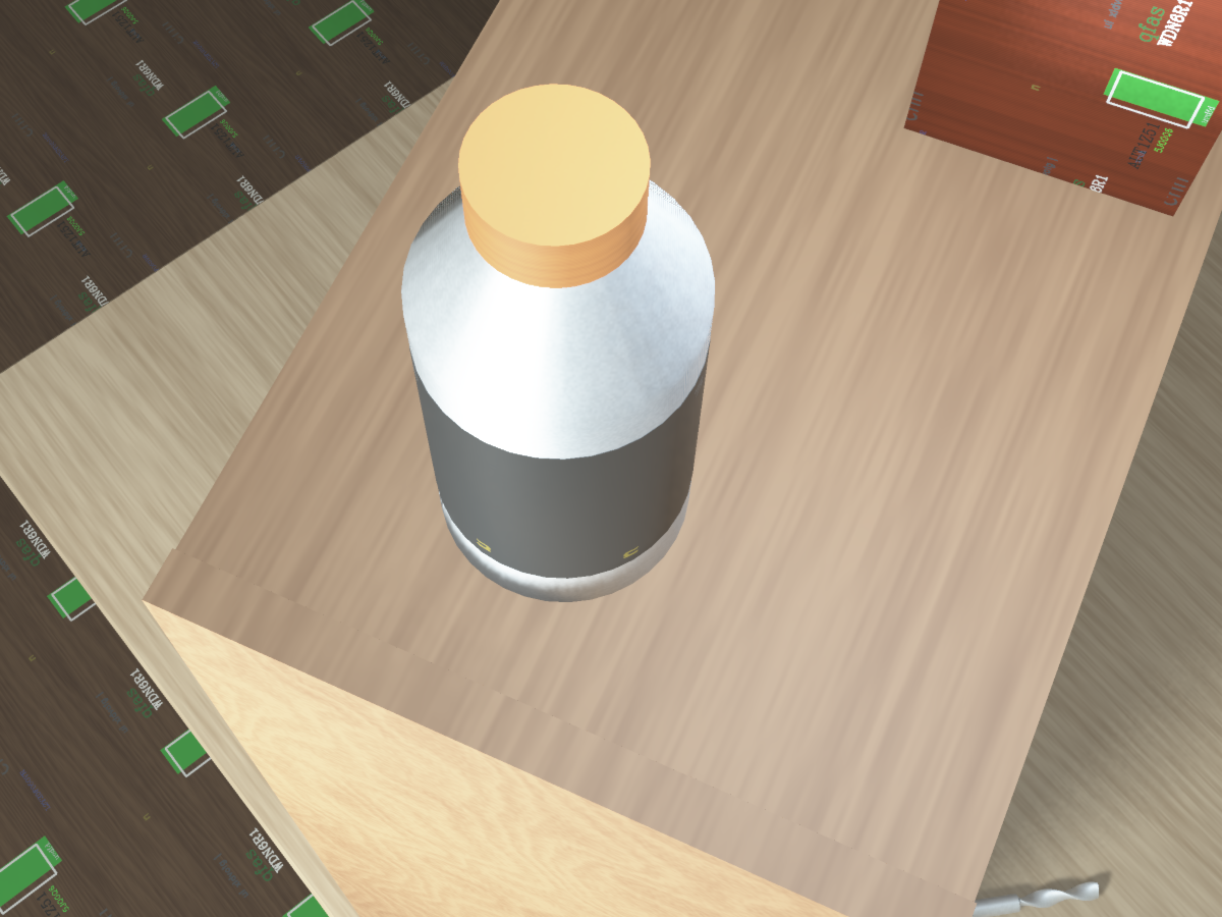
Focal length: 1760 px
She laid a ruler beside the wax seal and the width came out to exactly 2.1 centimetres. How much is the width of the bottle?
5.3 centimetres
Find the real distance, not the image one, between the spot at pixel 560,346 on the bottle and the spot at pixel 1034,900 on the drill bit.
72.5 centimetres
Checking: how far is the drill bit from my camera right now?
93 centimetres
